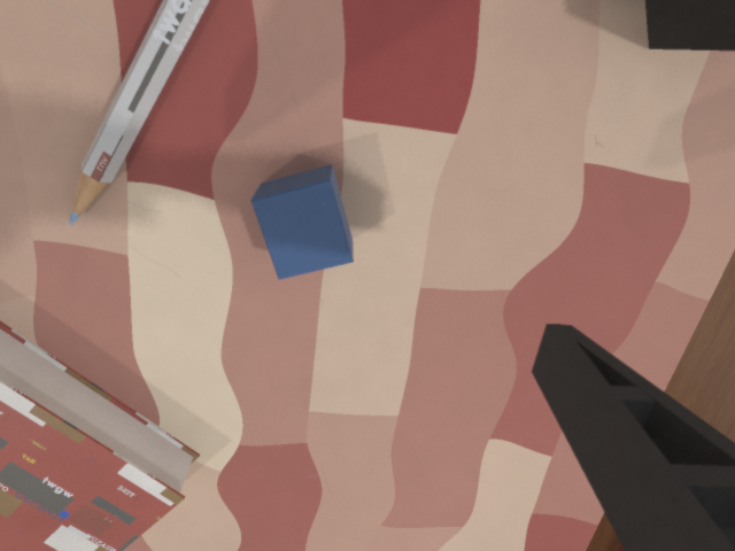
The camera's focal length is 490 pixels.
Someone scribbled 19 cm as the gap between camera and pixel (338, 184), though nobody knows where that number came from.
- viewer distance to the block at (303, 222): 12.5 cm
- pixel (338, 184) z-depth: 13.9 cm
